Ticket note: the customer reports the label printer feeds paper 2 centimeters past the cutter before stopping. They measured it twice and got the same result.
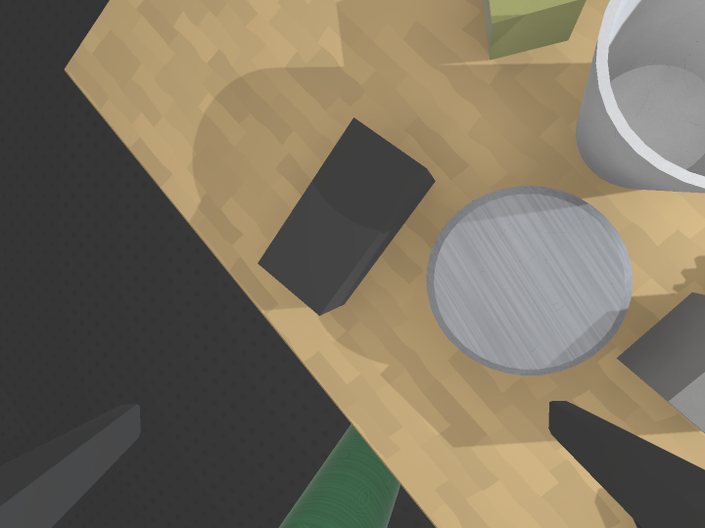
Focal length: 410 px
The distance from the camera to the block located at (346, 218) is 20 centimeters.
